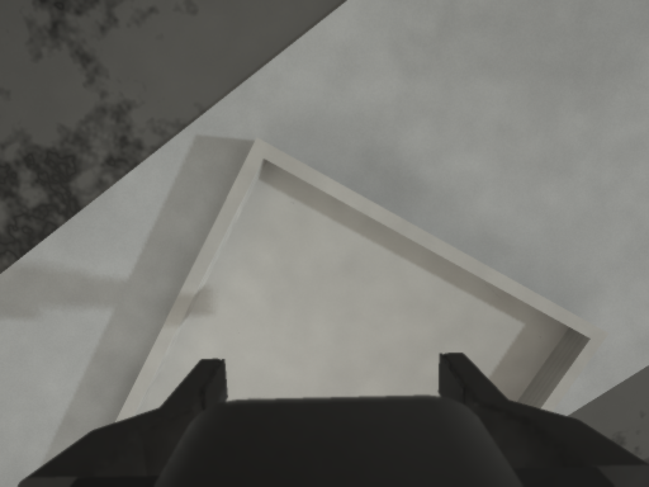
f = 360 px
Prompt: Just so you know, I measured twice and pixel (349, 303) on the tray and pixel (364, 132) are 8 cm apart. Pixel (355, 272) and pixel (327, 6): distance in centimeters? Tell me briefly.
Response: 11.6 centimeters

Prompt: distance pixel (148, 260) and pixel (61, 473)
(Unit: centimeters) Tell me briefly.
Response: 11.3 centimeters

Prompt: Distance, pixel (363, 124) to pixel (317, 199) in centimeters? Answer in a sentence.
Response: I get 3.9 centimeters.

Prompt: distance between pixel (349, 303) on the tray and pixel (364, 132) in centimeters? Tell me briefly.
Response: From what you told me, 8 centimeters.

